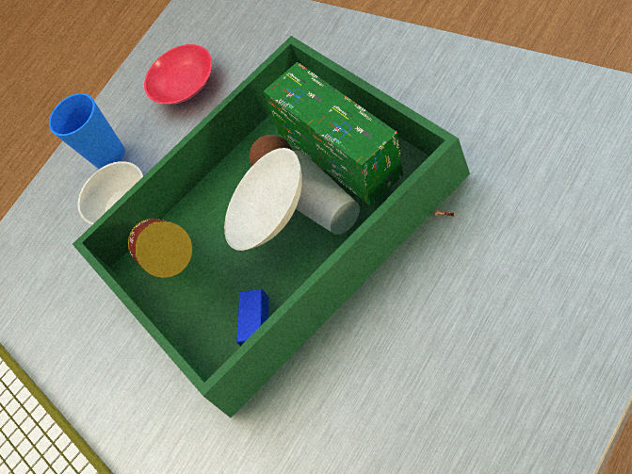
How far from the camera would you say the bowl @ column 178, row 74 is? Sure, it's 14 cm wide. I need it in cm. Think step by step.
Real size = 14.0 cm (from the question)
Edges: (153, 100), (205, 48)
Apparent size = √((205 − 153)² + (100 − 48)²) = 74 px
Focal length ≈ 850 px
Depth = focal length × real size / apparent size = 850 × 14.0 / 74 = 160.8 cm
